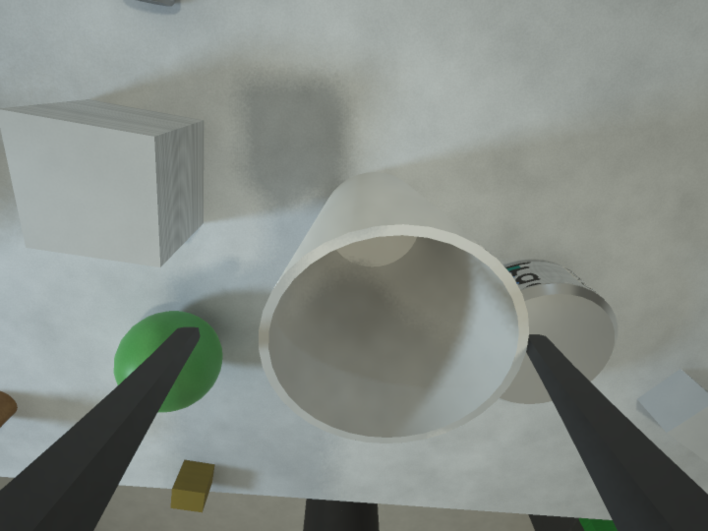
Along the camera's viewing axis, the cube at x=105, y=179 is 0.152 m out.
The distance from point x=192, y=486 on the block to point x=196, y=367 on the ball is 0.141 m.
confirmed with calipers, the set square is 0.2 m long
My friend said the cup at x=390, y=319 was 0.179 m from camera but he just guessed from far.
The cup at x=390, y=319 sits 0.188 m from the camera.
